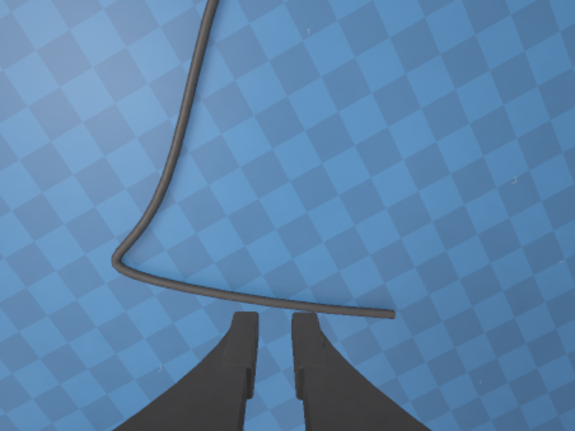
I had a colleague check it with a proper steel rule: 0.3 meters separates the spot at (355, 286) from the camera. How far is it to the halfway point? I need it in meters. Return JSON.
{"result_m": 0.15}
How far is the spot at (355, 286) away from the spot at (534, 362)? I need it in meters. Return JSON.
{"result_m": 0.187}
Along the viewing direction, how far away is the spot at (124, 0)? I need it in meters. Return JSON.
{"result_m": 0.241}
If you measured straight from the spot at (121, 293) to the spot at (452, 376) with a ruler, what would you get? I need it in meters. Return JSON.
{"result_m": 0.306}
